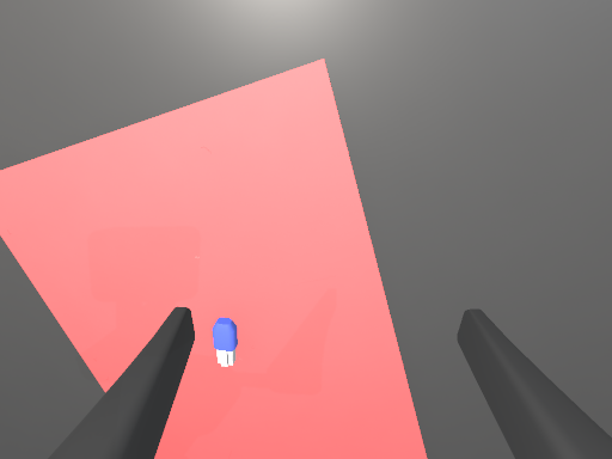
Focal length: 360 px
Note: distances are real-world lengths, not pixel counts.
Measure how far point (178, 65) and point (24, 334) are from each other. 10.4 in
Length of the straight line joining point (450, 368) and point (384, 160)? 6 in
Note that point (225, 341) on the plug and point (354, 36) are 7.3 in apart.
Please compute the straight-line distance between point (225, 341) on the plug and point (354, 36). 7.3 in
